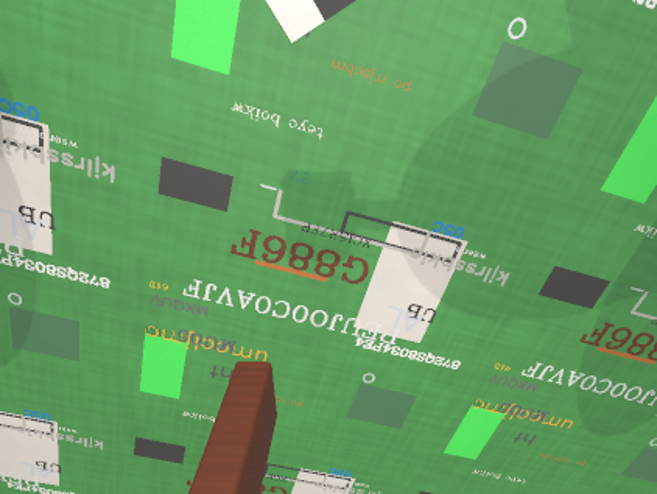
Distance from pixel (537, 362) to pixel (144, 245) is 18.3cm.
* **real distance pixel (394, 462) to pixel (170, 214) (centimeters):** 17.7
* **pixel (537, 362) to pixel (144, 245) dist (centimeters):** 18.3
